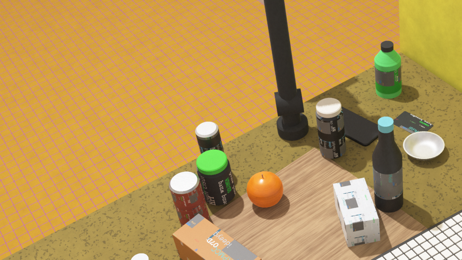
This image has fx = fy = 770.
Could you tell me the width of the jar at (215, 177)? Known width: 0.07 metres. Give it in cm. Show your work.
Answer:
Physical size: about 7.0 cm (from the question)
So the width is 7.0 cm.
